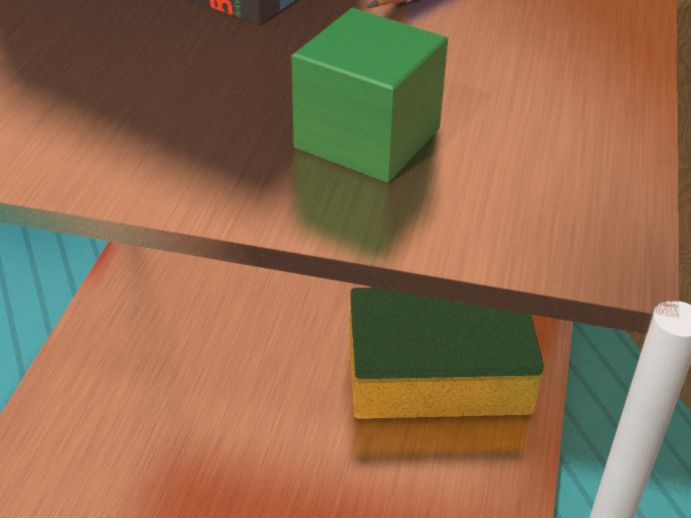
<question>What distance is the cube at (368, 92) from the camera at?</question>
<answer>Roughly 23.6 centimetres.</answer>
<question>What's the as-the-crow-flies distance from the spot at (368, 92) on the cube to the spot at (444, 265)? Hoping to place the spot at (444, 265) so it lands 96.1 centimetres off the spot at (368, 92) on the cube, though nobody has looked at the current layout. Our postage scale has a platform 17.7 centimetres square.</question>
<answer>My estimate is 4.4 centimetres.</answer>
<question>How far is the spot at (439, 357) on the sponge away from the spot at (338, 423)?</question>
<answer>About 6 centimetres.</answer>
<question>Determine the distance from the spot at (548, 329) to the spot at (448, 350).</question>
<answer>Roughly 8.6 centimetres in a straight line.</answer>
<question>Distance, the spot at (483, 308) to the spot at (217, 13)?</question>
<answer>I'd say 24 centimetres.</answer>
